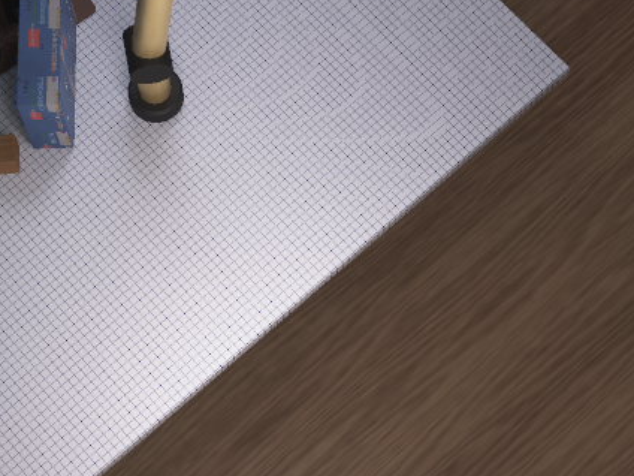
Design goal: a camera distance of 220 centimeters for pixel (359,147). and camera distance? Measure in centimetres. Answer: 239 centimeters
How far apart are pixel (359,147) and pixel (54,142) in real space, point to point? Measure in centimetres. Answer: 43 centimeters
